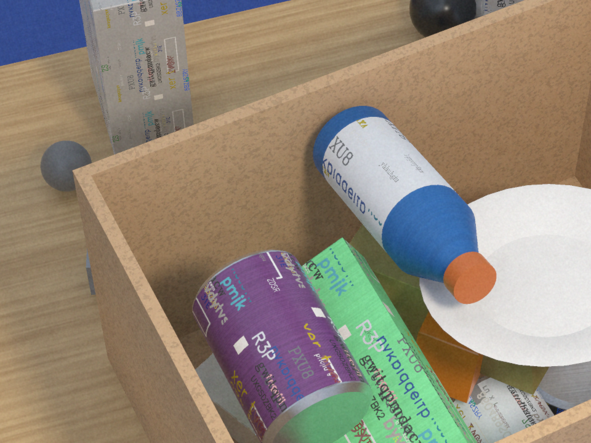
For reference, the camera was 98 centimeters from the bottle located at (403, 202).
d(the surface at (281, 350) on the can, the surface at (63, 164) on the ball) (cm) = 33
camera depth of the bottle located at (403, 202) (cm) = 98
